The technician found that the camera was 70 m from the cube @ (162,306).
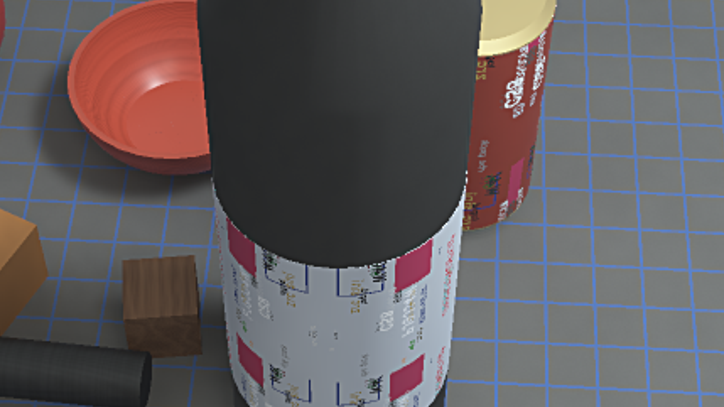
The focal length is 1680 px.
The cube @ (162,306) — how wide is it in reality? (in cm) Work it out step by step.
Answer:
70 m can't be right, so I'll go by the picture.
Depth ≈ 69.6 cm
Endpoints: (124, 310), (198, 304)
Apparent span = √((198 − 124)² + (310 − 304)²) = 74 px
Actual span = depth × apparent span / focal length = 69.6 × 74 / 1680 = 3.1 cm
